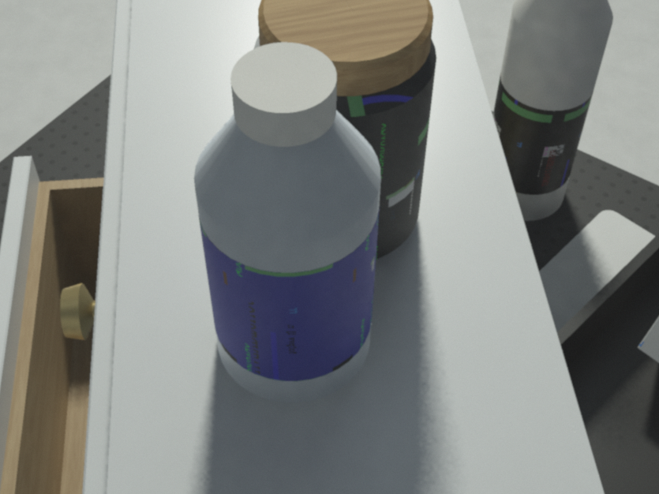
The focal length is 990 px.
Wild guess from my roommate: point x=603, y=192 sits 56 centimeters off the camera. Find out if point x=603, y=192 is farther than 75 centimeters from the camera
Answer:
Yes
